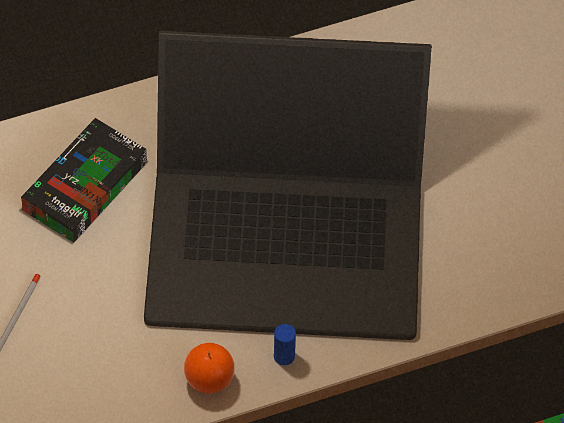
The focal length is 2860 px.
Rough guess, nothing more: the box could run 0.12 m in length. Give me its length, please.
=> close to 0.17 m
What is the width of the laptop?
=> 0.35 m wide.
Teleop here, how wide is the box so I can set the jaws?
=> It's about 0.09 m across.
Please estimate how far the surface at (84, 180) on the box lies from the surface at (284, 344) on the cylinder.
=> About 0.38 m apart.
